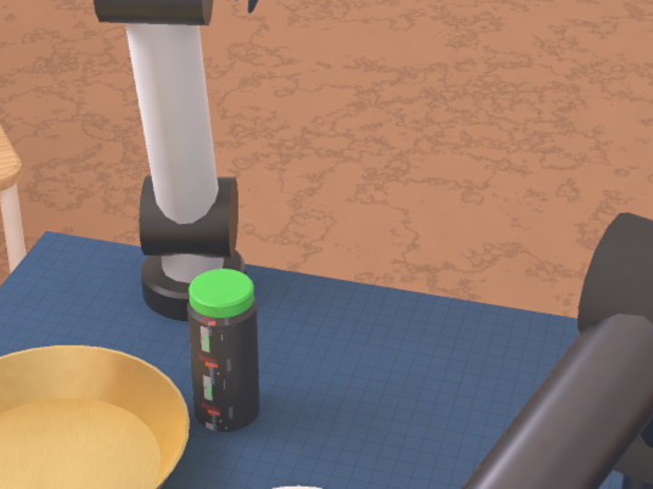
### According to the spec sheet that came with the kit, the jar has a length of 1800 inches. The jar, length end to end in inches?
1800 inches can't be right. It looks like about 5.9 inches.

